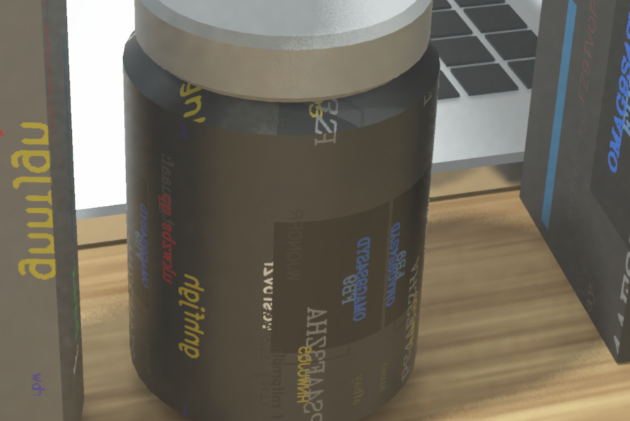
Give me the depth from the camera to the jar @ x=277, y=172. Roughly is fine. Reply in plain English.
The depth of the jar @ x=277, y=172 is 0.36 m.
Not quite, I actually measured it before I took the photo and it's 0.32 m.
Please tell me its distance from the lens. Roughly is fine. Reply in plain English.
The jar @ x=277, y=172 sits 0.32 m from the camera.
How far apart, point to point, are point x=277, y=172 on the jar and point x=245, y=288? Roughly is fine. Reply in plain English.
The 3D distance between point x=277, y=172 on the jar and point x=245, y=288 comes to 0.03 m.
